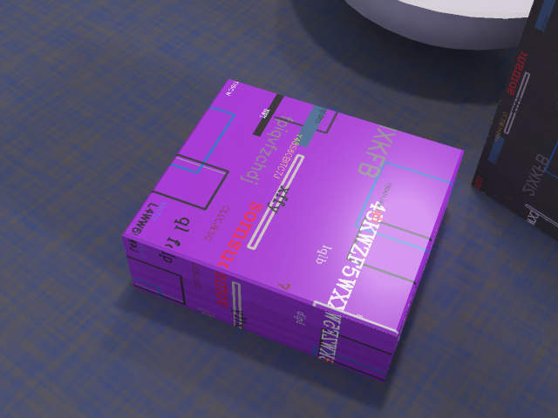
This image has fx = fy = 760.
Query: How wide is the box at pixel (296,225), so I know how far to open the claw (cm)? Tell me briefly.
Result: Probably around 8.5 cm.
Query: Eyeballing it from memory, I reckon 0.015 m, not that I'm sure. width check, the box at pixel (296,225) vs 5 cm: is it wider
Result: yes
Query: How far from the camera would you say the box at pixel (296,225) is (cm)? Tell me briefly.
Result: Roughly 22.8 cm.
